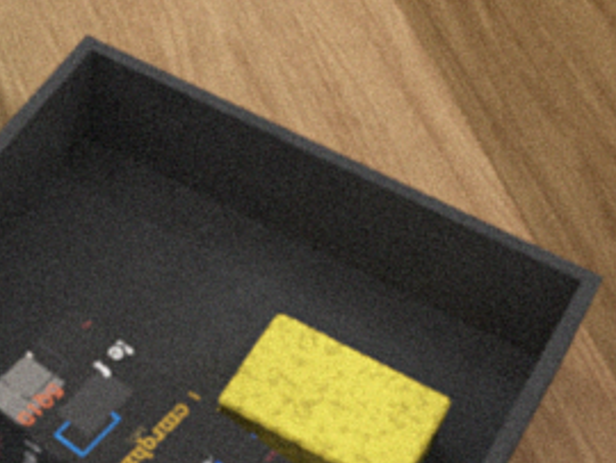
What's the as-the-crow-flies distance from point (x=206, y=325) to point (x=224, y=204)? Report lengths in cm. 8.3
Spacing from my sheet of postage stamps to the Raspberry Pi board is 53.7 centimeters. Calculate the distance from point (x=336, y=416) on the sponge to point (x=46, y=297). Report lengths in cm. 17.6
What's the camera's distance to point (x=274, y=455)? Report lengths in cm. 67.5
